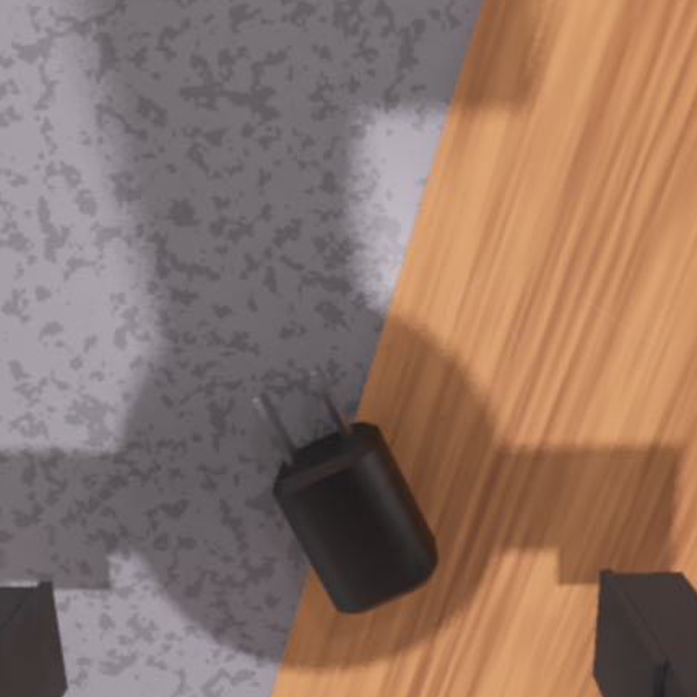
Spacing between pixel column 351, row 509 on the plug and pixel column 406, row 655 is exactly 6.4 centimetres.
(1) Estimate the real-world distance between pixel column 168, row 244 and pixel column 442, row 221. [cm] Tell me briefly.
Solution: It comes to 6.9 centimetres.
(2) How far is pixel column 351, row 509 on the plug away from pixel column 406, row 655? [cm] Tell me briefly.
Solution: Straight line: 6.4 centimetres.
